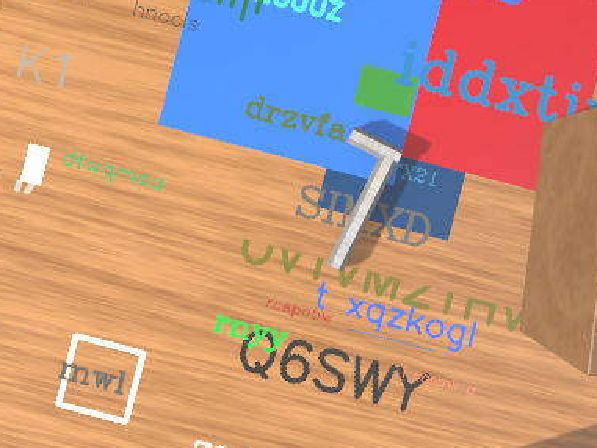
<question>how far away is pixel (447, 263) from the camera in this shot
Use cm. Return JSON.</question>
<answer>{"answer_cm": 24}</answer>
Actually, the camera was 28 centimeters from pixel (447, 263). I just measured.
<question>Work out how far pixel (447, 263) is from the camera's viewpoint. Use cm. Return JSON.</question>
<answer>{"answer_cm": 28}</answer>
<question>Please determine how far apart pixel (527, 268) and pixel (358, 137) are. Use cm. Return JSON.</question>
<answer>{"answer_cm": 7}</answer>
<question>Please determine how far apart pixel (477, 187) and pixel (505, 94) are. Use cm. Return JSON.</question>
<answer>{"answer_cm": 3}</answer>
